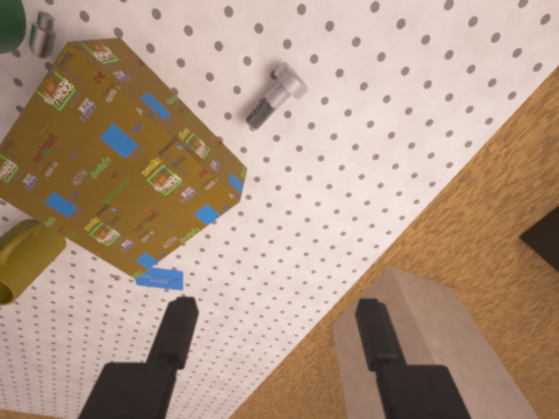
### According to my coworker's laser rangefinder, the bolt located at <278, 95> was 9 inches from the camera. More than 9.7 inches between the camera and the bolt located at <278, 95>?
nope

